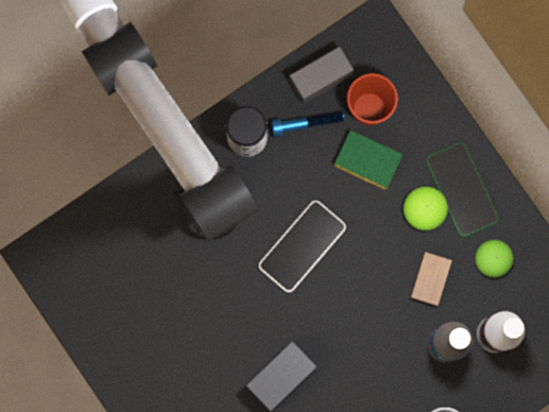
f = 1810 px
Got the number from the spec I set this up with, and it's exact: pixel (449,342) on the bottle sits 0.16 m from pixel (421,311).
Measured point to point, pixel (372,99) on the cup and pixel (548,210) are 0.75 m apart.
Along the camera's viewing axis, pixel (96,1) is 1.92 m out.
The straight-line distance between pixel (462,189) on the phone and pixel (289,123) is 0.22 m.
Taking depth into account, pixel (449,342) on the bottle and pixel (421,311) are 0.16 m apart.
